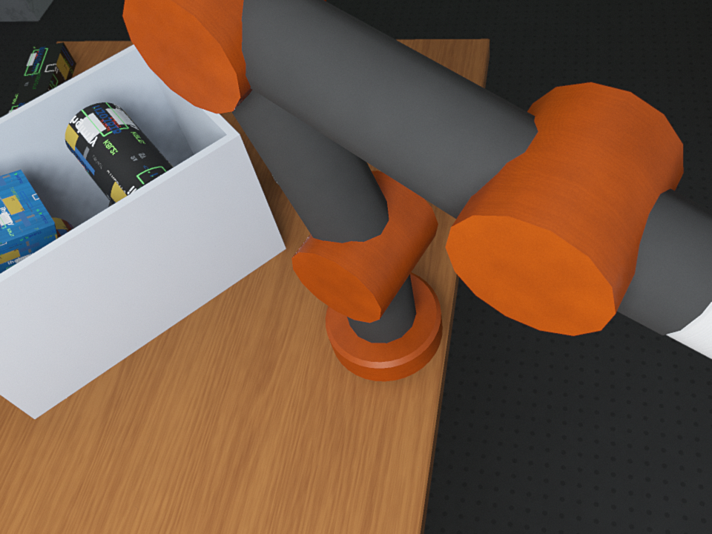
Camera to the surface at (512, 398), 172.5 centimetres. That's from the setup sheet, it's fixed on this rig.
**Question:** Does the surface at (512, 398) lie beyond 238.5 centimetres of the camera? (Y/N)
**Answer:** N

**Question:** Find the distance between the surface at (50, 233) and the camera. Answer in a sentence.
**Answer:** It's 87.6 centimetres away.

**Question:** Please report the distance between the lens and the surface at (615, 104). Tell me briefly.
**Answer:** Depth: 42.2 centimetres.

